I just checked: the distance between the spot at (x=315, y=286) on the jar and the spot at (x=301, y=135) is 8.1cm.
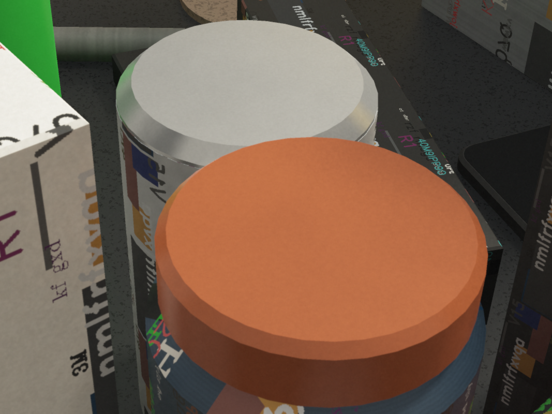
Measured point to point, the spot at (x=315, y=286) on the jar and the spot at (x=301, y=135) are 8.1cm apart.
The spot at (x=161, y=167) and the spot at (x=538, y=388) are 12.4cm apart.
